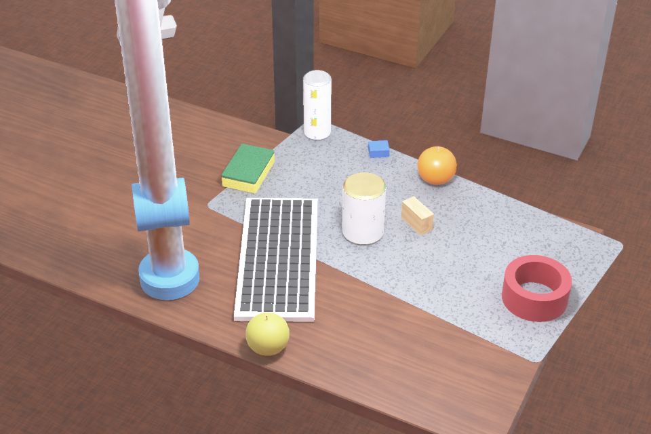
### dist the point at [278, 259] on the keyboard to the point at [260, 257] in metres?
0.03

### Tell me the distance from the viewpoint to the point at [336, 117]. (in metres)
3.52

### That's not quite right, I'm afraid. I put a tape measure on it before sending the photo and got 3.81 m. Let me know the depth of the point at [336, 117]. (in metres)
3.81

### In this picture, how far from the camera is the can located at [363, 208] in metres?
2.02

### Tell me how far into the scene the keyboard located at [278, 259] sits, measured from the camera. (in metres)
2.03

